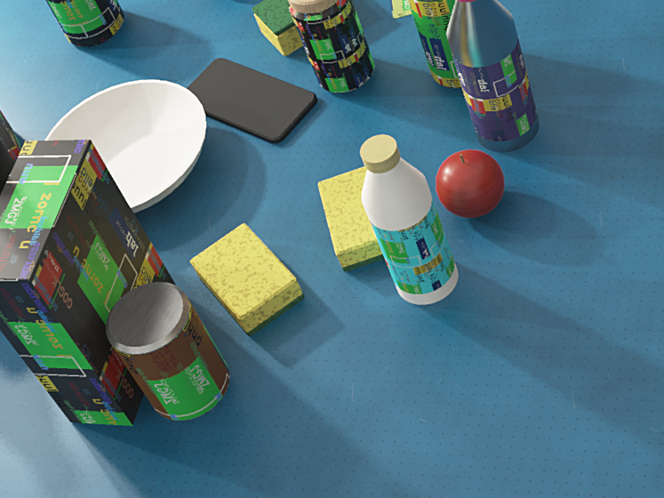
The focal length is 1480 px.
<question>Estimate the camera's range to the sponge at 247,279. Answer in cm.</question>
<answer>~133.2 centimetres.</answer>
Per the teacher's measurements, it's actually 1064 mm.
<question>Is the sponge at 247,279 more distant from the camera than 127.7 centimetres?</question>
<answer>No.</answer>
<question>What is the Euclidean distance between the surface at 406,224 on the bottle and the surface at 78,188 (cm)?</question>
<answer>~21.5 centimetres.</answer>
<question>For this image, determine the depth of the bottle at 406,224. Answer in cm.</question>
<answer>~97 centimetres.</answer>
